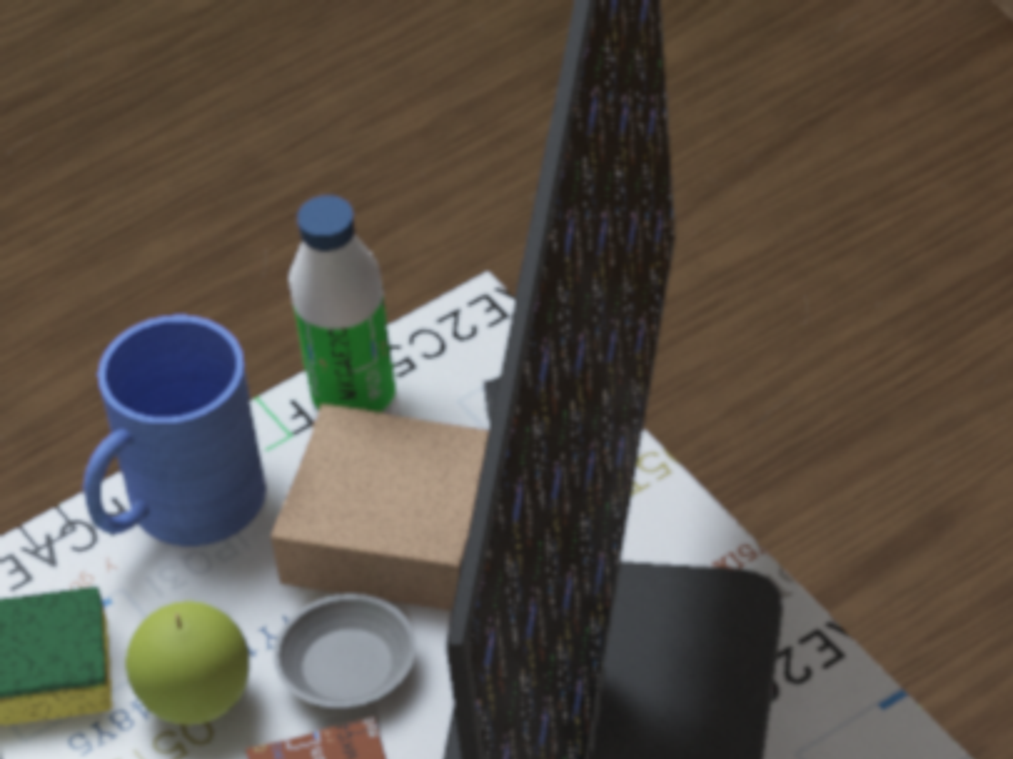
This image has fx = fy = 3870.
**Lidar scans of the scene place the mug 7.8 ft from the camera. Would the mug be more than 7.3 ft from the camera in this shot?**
Yes.

